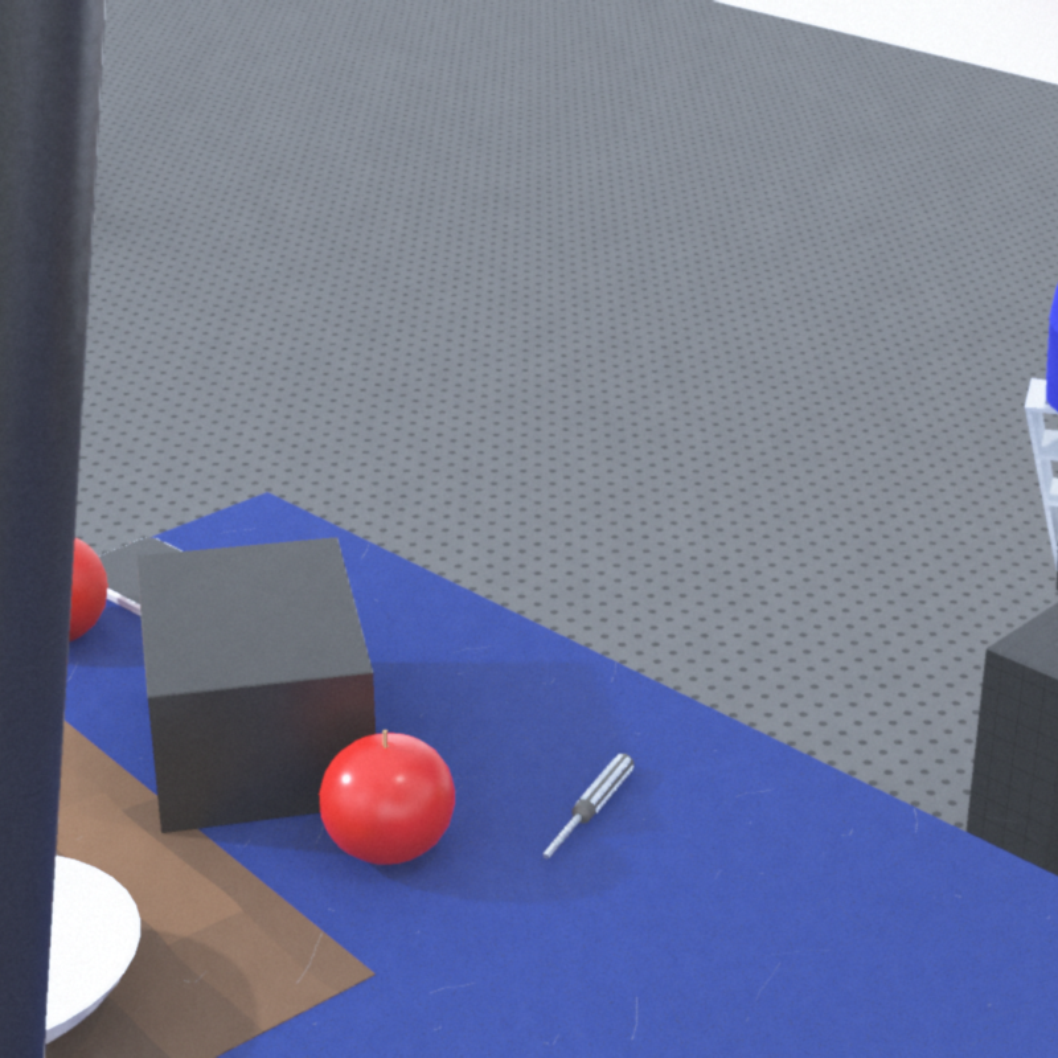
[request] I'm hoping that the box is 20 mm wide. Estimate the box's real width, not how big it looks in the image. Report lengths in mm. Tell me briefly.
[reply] Just about 121 millimetres.
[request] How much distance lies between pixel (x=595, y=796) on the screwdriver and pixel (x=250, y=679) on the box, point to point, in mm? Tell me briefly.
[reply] About 207 millimetres.
